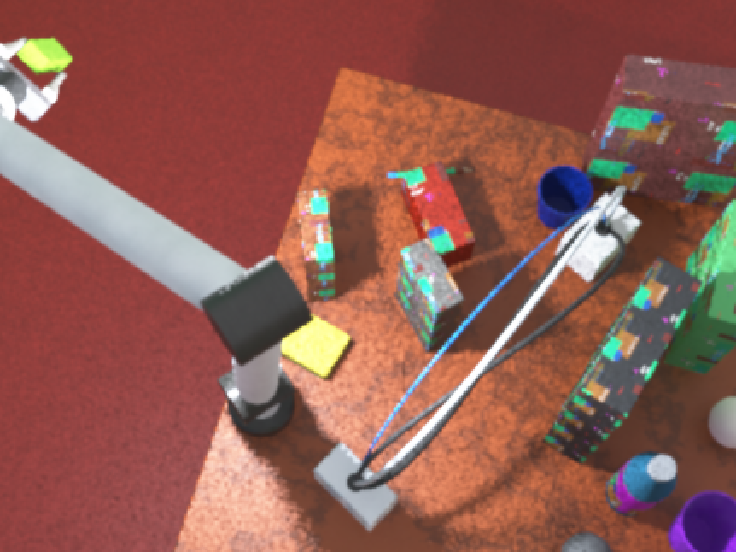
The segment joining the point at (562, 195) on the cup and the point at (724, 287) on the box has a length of 0.323 m.
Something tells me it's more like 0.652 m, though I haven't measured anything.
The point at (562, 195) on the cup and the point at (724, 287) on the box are 0.323 m apart.
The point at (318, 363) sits 1.585 m from the camera.
